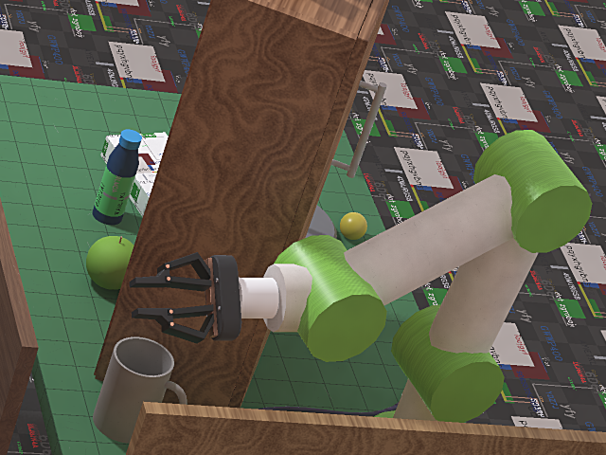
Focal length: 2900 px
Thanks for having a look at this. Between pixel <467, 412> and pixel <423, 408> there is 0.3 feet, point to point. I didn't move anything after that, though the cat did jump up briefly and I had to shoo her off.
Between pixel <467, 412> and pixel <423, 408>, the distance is 0.3 feet.
